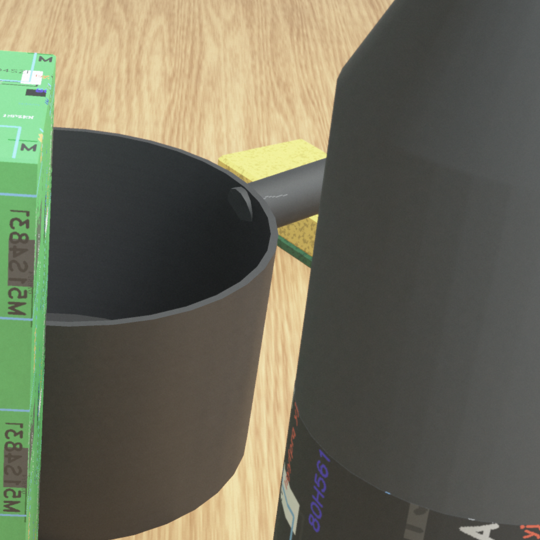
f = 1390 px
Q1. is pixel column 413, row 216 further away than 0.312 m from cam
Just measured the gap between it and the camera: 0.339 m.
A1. Yes.

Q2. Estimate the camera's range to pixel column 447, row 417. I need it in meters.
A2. 0.355 m.

